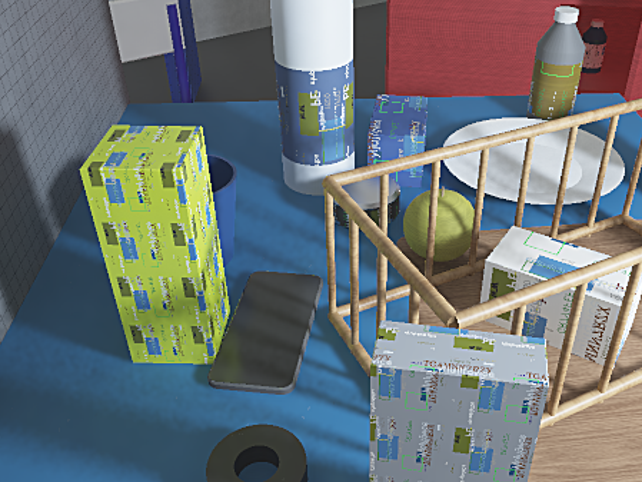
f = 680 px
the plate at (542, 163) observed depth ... 86cm
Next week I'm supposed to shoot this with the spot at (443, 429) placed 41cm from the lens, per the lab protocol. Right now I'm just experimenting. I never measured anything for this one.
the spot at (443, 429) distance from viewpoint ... 38cm
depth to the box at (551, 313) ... 58cm
